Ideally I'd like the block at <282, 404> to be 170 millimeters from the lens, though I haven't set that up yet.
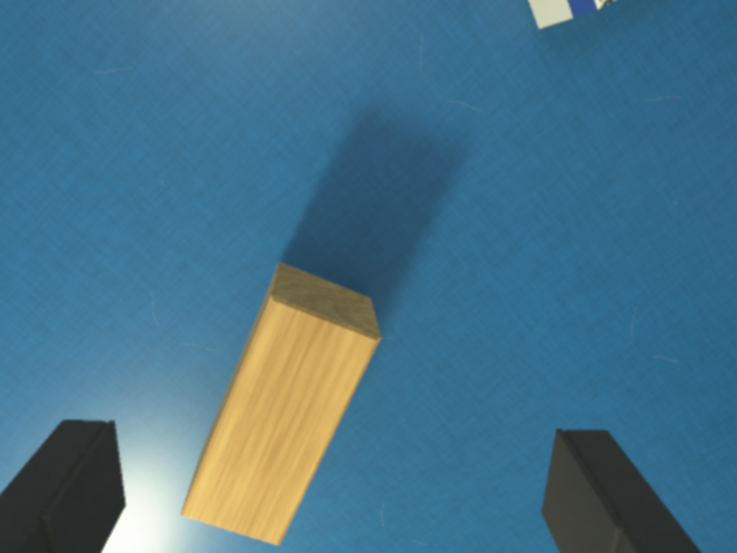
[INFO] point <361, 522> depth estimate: 296 millimeters
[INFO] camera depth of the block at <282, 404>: 218 millimeters
